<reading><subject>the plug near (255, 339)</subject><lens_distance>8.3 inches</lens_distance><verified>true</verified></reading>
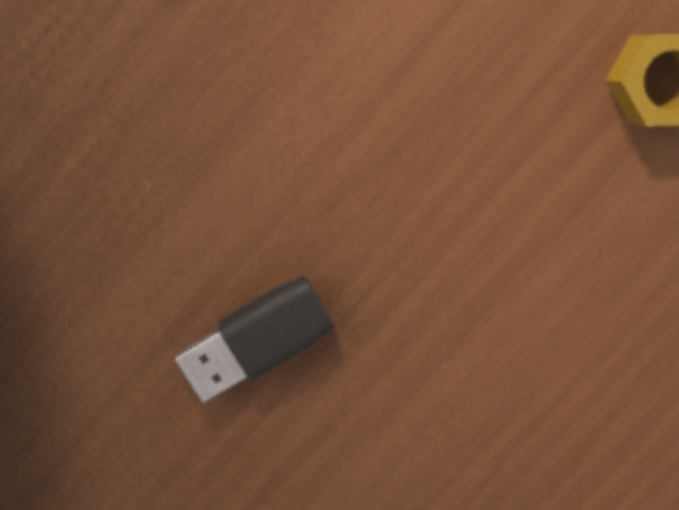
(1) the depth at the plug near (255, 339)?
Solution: 8.3 inches
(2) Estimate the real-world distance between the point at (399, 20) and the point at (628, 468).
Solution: approximately 4.7 inches
